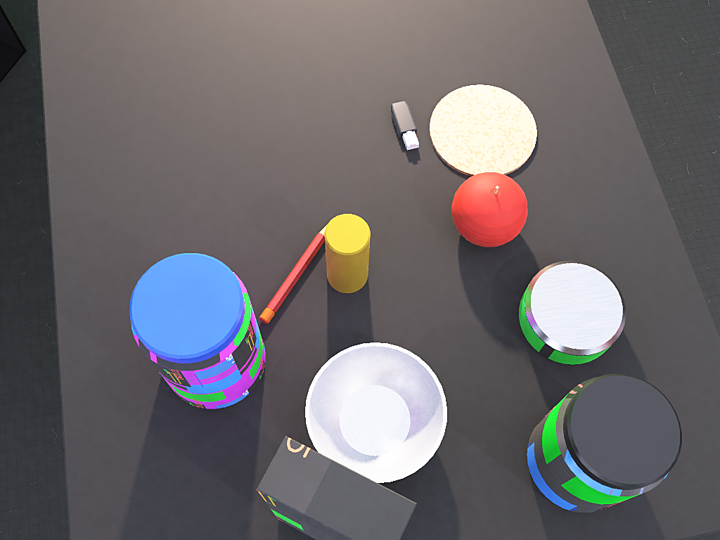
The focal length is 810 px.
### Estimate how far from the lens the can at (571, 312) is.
about 0.672 m

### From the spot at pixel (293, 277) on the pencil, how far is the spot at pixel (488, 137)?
about 0.235 m

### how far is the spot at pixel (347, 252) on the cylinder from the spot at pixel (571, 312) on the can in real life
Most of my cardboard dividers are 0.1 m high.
about 0.196 m

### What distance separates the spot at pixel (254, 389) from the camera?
about 0.678 m

